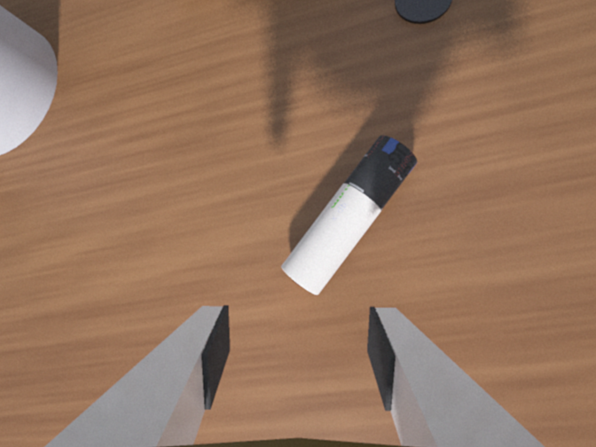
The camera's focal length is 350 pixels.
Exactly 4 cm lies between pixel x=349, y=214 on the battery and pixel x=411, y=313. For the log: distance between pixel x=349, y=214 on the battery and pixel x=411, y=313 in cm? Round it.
4 cm
